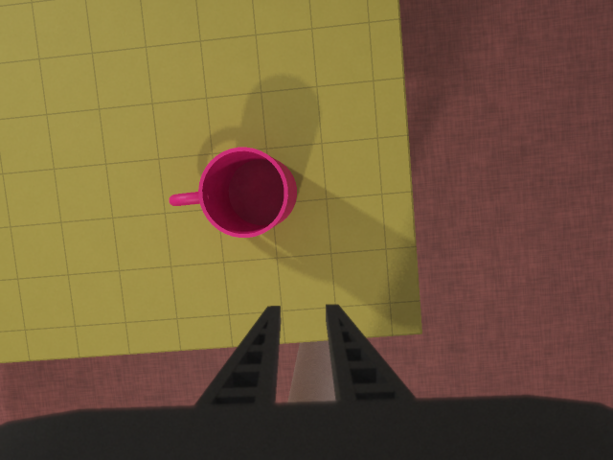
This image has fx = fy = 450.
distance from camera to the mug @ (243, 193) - 44 cm
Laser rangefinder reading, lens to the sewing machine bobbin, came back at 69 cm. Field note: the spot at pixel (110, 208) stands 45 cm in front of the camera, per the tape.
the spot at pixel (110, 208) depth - 45 cm
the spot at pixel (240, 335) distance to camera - 45 cm
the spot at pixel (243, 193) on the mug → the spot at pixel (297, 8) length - 18 cm
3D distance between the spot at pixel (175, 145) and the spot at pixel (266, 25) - 14 cm
